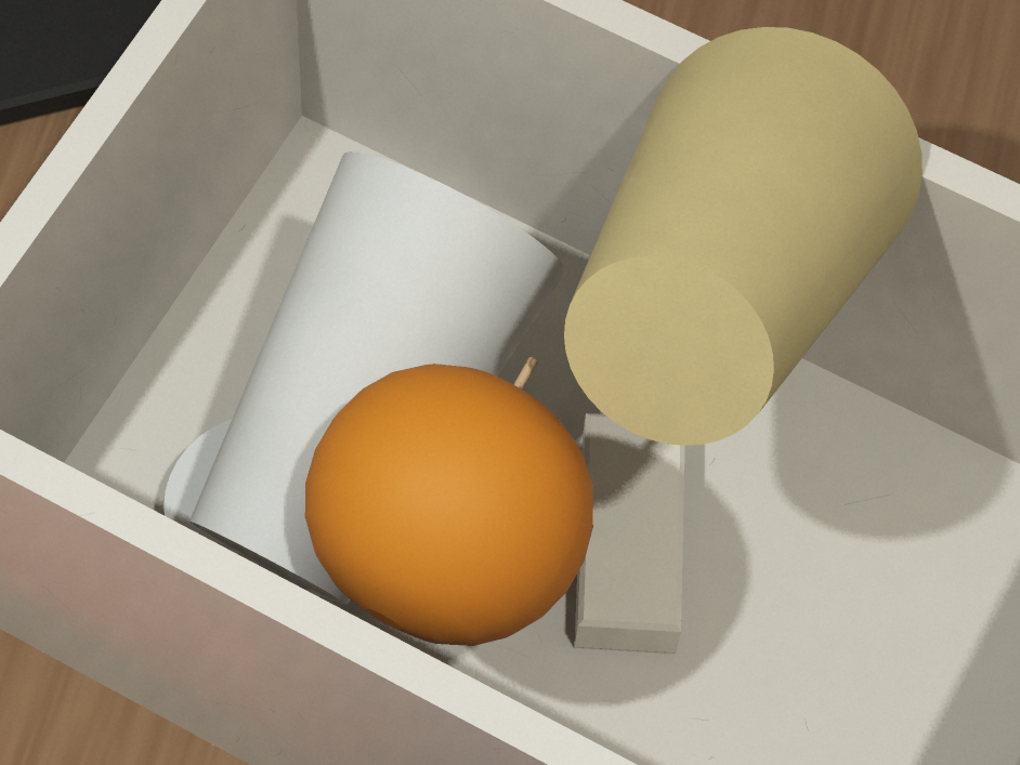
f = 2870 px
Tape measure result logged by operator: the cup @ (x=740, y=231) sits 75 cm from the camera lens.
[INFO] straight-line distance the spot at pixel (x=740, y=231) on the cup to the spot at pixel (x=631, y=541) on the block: 17.3 cm
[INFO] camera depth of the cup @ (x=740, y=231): 75 cm
